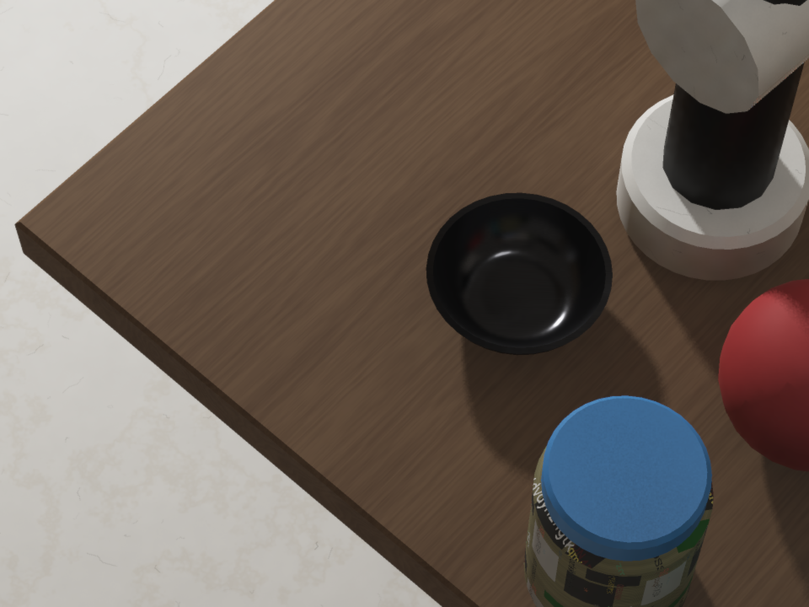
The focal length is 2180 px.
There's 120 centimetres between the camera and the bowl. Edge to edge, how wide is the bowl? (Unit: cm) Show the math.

Depth = 120.0 cm (as stated)
Endpoints: (426, 273), (612, 273)
Apparent size = 612 − 426 = 186 px
True size = depth × apparent size / focal length = 120.0 × 186 / 2180 = 10.2 cm
